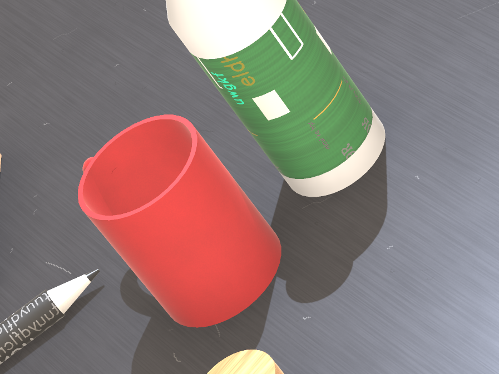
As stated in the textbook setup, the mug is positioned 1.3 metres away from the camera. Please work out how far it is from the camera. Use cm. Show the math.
Depth = 130.0 cm (given)
Answer: 130.0 cm
